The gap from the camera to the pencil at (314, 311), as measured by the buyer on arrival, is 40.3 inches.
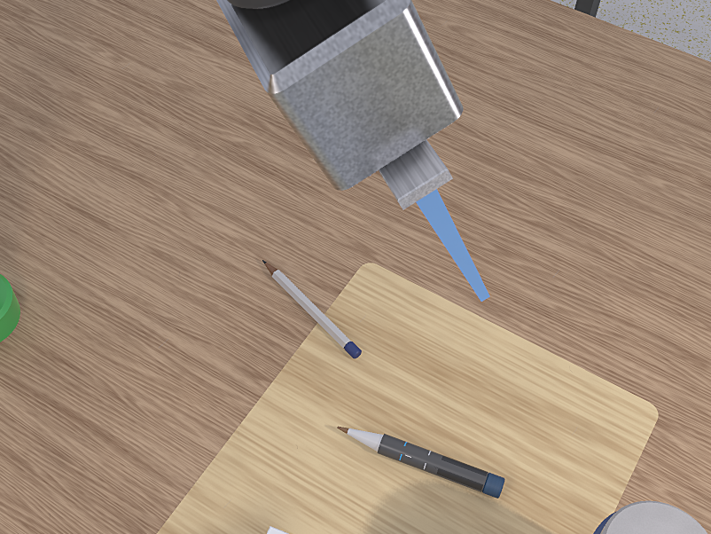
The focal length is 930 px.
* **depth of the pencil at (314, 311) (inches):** 40.3
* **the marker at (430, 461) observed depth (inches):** 36
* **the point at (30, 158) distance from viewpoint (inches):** 45.7
